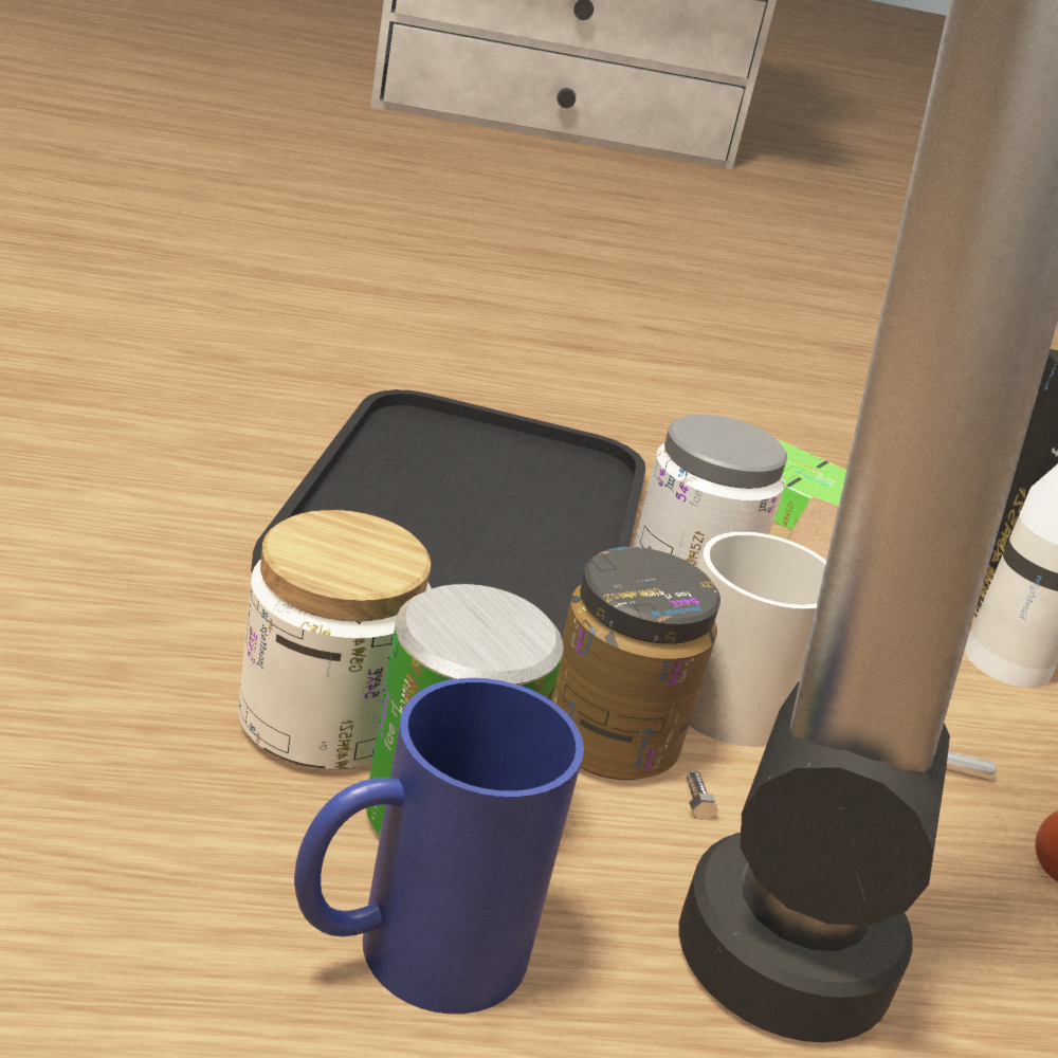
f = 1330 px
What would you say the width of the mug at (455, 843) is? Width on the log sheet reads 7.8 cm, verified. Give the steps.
Real span ≈ 7.8 cm (from the question)
Answer: 7.8 cm
